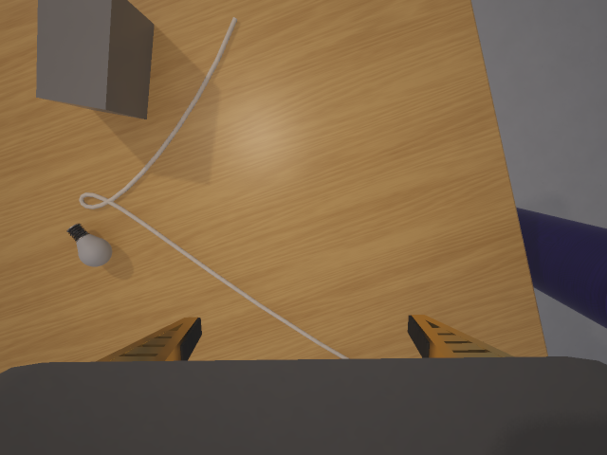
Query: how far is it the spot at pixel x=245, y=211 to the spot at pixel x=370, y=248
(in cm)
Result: 11.3 centimeters
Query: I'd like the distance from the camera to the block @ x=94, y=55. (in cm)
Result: 21.3 centimeters
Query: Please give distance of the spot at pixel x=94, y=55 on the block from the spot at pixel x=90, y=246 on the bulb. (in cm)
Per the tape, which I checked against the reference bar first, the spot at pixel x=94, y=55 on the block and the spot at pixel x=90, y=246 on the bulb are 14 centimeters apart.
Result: 14 centimeters
